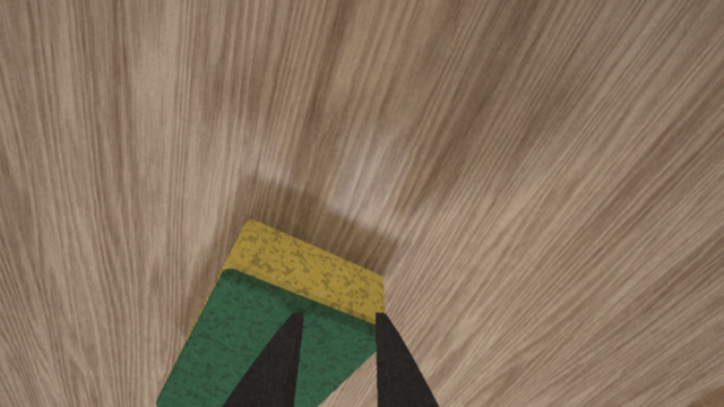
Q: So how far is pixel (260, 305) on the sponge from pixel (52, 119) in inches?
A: 4.2
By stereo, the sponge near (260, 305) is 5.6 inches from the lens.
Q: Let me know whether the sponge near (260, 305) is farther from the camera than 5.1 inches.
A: Yes.
